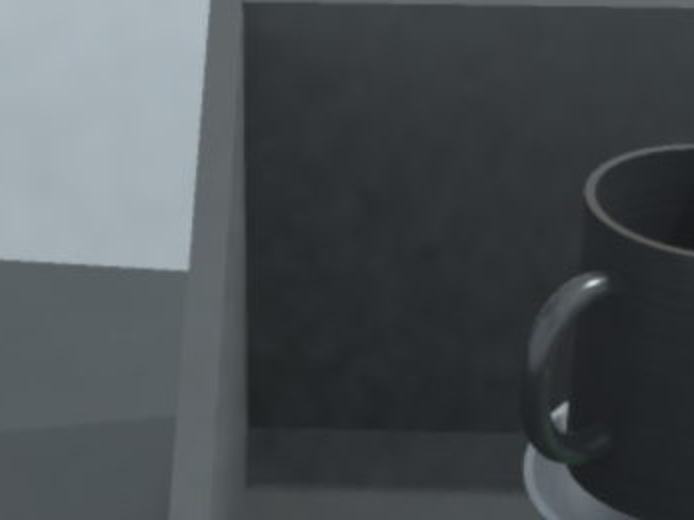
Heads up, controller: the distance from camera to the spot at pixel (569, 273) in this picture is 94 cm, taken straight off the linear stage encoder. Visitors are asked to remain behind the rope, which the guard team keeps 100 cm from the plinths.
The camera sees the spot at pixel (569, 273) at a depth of 94 cm.
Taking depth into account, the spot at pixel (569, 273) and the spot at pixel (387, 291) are 6 cm apart.
